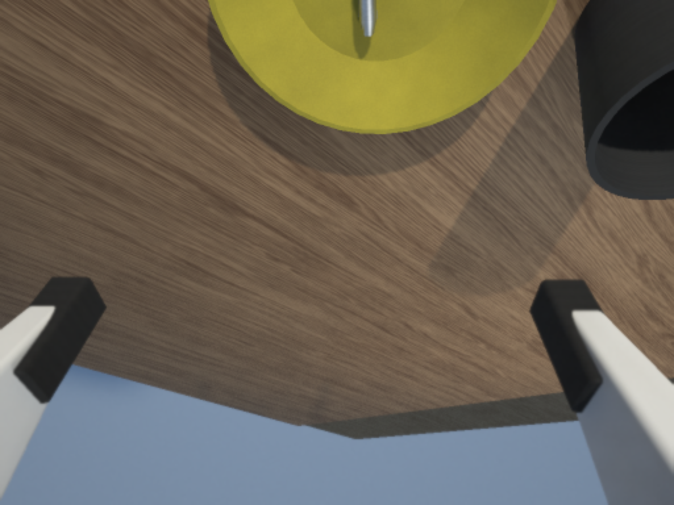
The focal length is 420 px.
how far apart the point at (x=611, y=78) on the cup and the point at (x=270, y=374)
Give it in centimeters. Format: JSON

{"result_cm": 66.7}

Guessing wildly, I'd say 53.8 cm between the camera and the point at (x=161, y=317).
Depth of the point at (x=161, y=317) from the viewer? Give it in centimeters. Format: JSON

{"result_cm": 55.3}

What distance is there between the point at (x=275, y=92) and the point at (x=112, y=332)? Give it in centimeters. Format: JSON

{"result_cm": 53.7}

